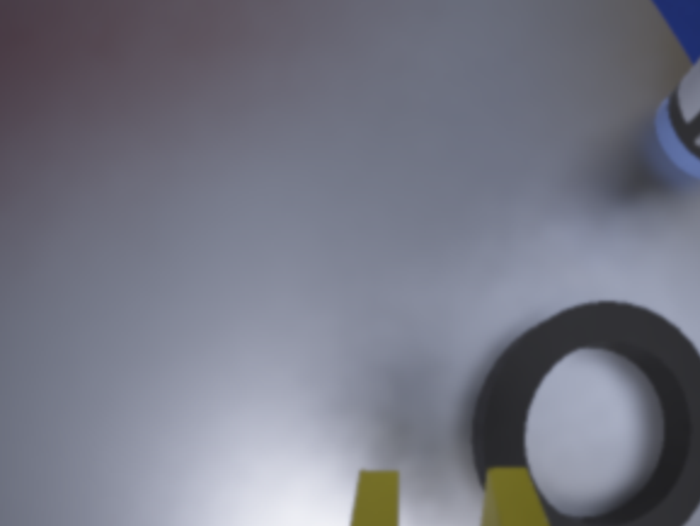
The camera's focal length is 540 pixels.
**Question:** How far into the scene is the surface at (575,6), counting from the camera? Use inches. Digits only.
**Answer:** 10.9

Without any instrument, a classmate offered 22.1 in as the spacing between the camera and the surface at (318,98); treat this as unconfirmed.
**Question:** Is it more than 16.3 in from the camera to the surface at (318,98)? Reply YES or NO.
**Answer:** NO

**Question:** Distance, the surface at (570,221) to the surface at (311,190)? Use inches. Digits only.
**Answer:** 4.8

